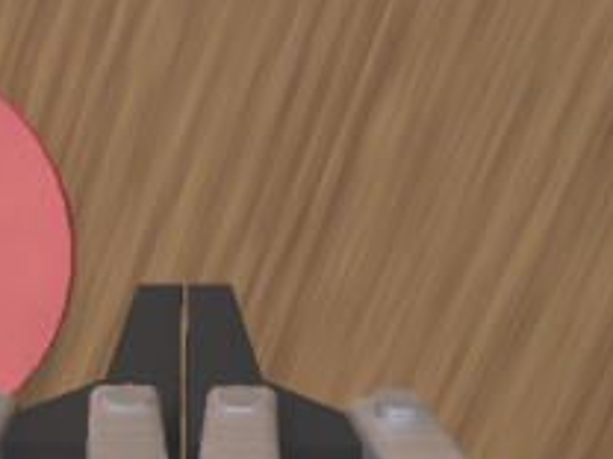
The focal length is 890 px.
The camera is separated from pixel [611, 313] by 22.1 centimeters.
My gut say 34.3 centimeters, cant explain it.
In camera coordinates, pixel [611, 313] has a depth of 22.1 centimeters.
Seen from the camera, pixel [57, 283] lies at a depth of 22.5 centimeters.
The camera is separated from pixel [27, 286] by 22.5 centimeters.
